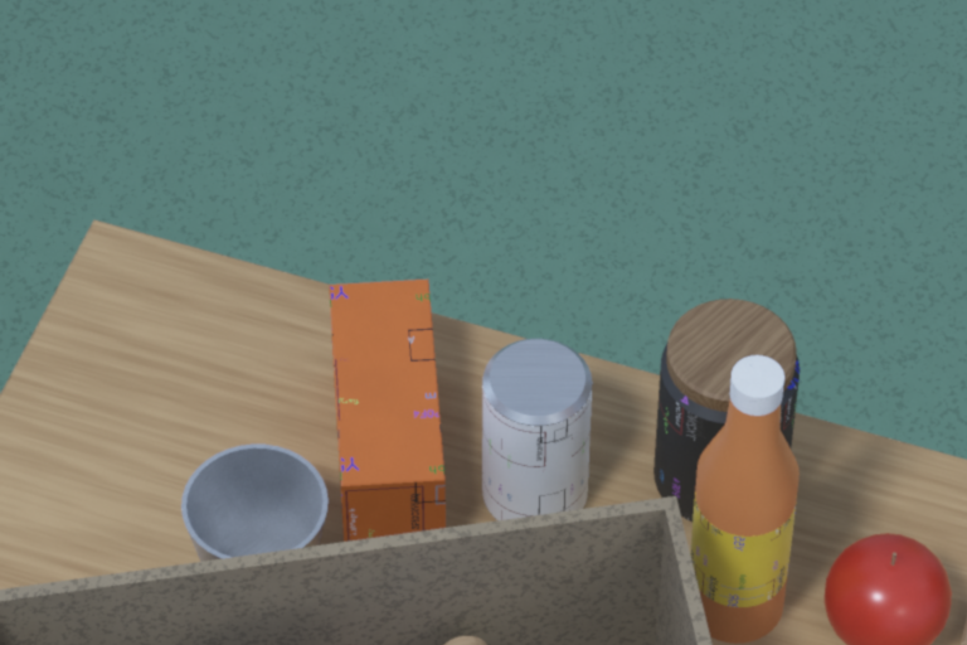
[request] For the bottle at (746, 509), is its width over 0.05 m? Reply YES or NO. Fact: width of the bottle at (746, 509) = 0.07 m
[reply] YES.
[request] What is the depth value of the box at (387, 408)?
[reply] 2.67 m.
